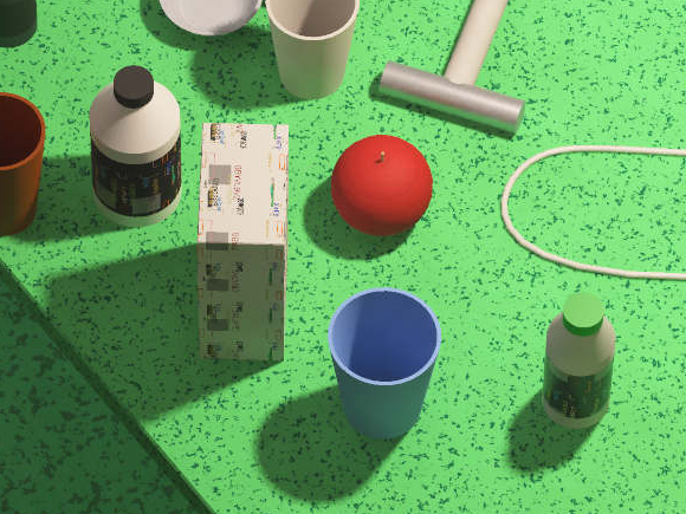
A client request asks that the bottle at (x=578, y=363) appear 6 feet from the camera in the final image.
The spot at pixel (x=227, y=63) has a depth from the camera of 16 feet.
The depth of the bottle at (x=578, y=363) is 15 feet.
